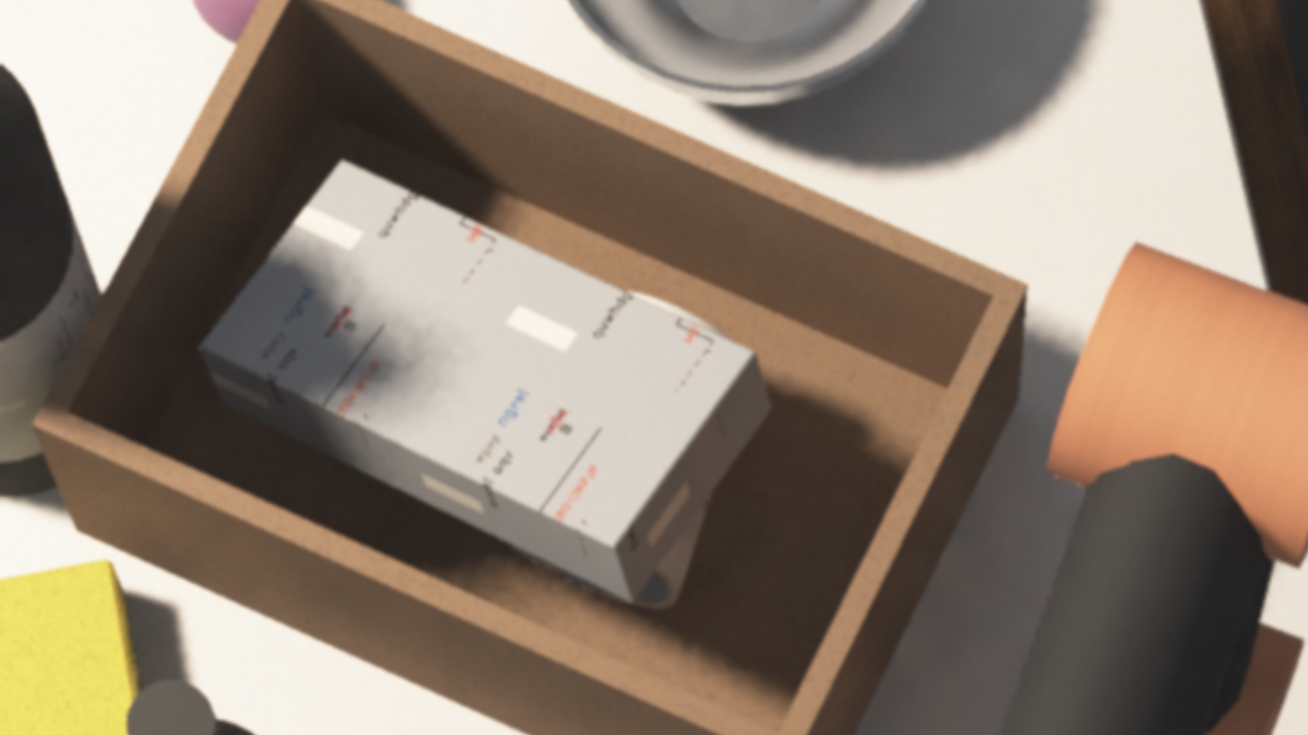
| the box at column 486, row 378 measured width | 0.1 metres |
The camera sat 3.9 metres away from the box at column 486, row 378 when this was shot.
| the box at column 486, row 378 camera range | 3.9 metres |
